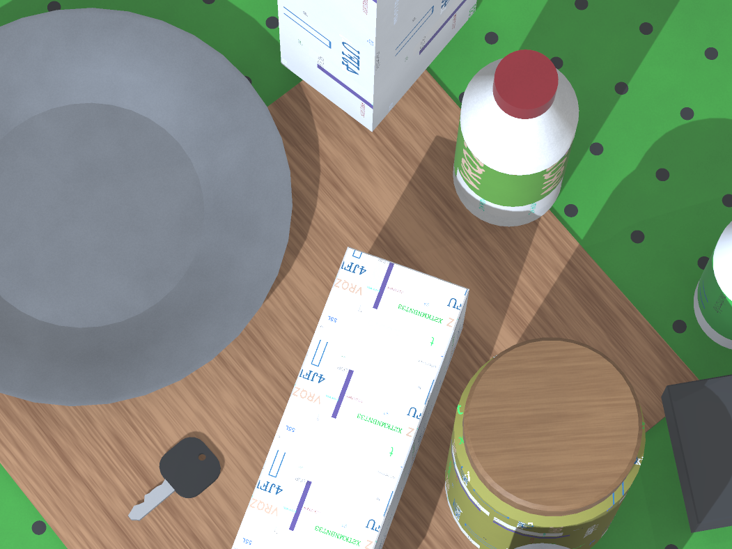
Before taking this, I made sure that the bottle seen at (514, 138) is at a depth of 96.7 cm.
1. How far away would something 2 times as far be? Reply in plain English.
It works out to 193.4 cm.
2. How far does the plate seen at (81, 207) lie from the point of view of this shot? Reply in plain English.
In camera coordinates, the plate seen at (81, 207) has a depth of 104.7 cm.
